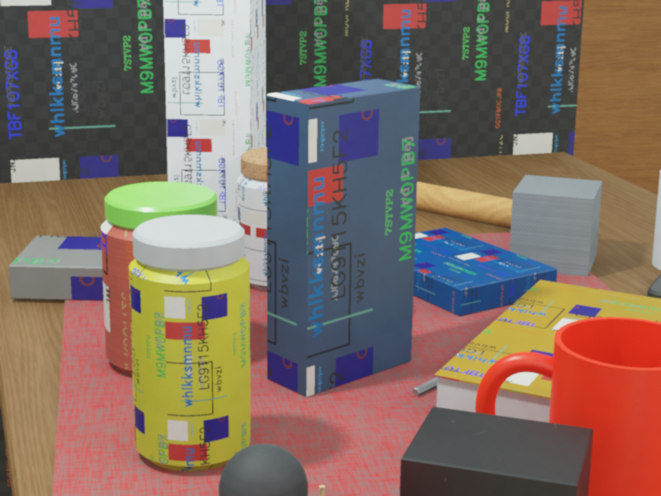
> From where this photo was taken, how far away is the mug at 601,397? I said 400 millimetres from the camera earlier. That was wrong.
Around 587 millimetres.
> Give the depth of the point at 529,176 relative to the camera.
Around 1055 millimetres.
